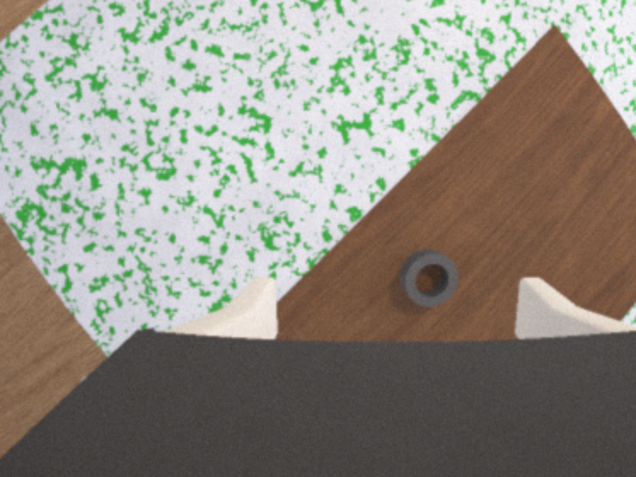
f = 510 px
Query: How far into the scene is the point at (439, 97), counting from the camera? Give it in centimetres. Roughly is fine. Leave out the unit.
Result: 44
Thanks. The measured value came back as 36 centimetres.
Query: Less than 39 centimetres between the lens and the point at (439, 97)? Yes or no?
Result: yes
